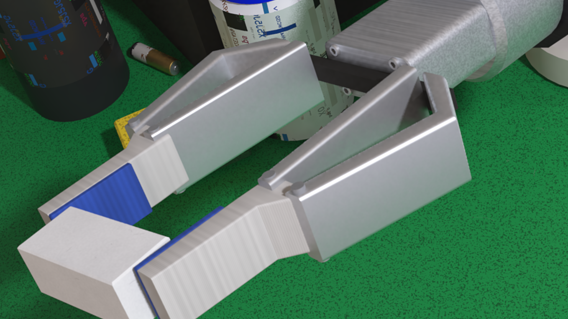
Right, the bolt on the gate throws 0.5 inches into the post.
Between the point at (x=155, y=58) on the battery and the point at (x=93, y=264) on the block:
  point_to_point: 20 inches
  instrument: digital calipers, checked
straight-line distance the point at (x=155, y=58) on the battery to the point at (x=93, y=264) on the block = 20 inches
